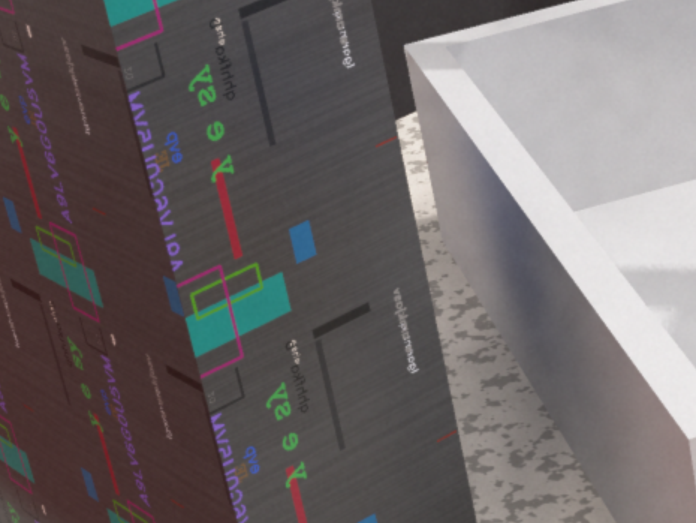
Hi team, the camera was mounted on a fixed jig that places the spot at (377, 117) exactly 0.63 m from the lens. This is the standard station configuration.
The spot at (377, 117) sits 0.63 m from the camera.
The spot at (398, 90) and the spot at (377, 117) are 0.65 m apart.
